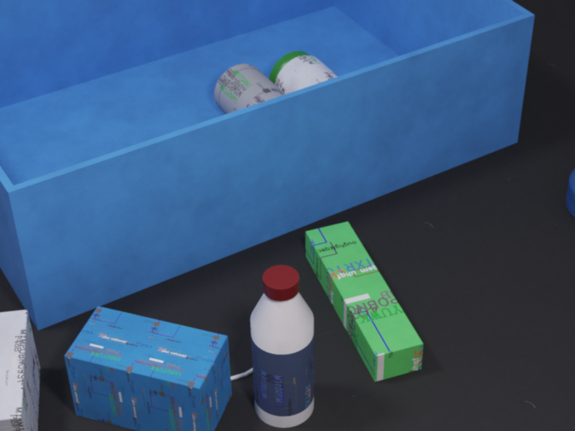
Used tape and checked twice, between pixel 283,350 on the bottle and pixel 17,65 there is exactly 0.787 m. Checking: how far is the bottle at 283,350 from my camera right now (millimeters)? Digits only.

1187

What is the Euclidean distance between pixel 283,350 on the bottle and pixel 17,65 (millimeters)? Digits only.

787

